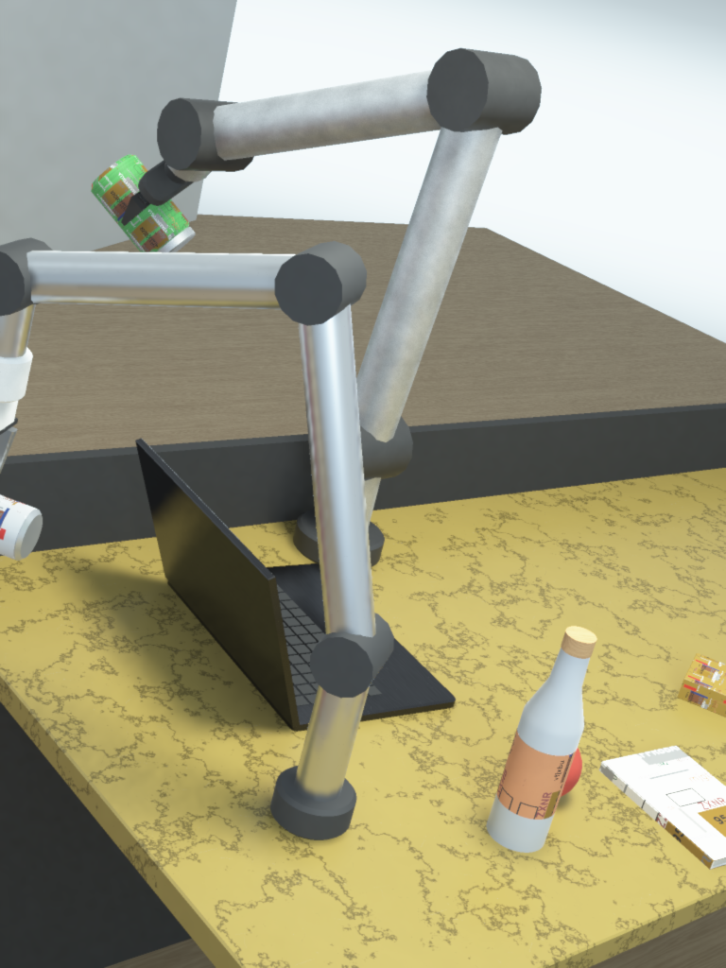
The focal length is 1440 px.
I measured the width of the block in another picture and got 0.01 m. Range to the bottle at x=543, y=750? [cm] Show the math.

Physical span ≈ 5.9 cm
Edges: (517, 728), (576, 748)
Span in pixels = sqrt((576 - 517)^2 + (748 - 728)^2) = 62 px
Distance from the camera = focal length * physical span / span in pixels = 1440 * 5.9 / 62 = 137.0 cm
